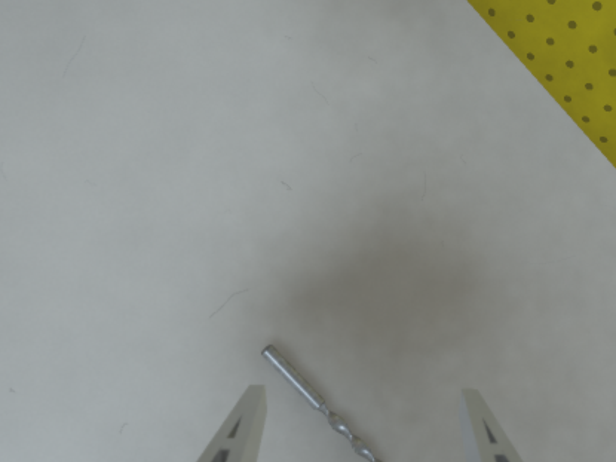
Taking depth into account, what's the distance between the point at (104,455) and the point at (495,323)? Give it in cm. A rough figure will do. 15
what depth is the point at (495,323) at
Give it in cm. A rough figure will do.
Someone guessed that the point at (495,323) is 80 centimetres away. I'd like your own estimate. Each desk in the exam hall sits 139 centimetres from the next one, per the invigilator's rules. 20
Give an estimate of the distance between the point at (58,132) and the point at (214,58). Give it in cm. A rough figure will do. 6
